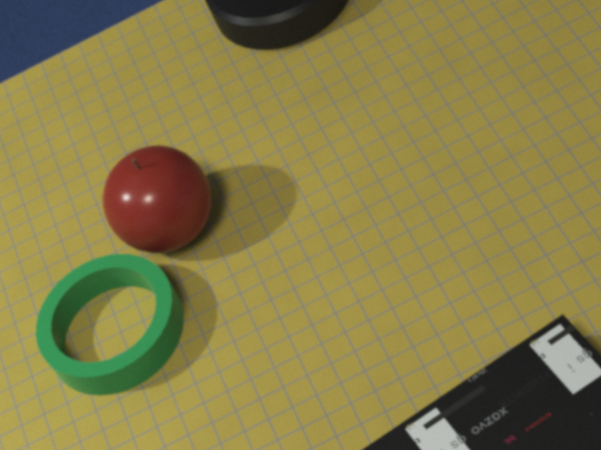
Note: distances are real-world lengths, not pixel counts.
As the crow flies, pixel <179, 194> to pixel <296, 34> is 188 mm.
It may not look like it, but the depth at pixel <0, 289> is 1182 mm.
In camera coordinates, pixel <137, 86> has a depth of 1269 mm.
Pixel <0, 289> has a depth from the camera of 1182 mm.
